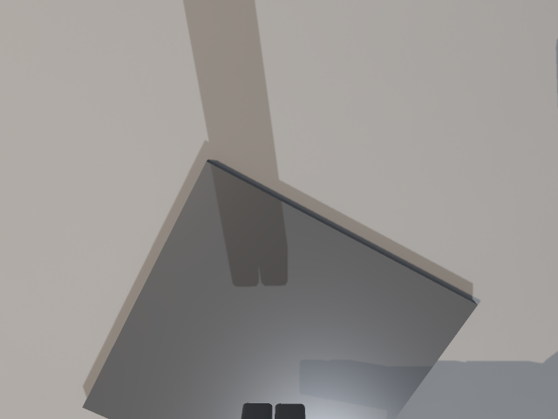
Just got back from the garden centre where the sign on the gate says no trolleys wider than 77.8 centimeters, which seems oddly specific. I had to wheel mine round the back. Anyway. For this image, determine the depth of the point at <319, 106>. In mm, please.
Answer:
119
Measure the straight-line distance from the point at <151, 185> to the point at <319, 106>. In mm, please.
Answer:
52
